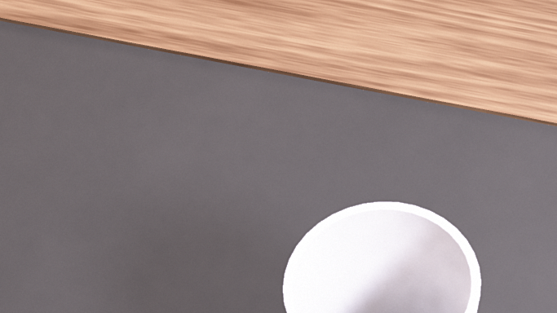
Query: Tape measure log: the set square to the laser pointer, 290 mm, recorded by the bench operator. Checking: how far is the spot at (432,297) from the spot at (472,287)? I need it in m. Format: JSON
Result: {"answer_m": 0.05}
